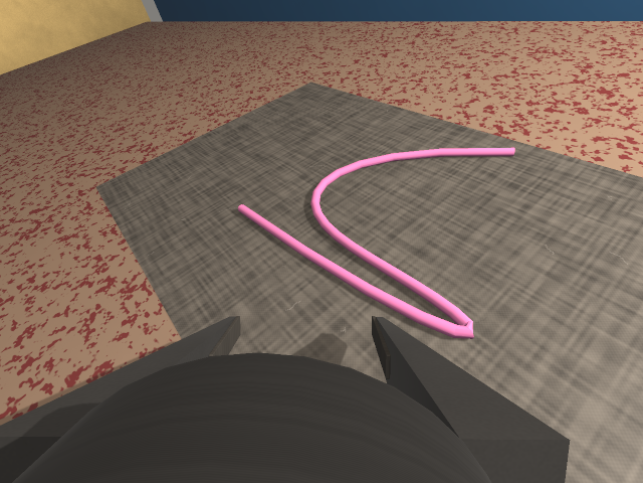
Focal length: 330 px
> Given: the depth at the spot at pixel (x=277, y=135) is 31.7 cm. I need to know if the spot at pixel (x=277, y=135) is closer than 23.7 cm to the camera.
No.
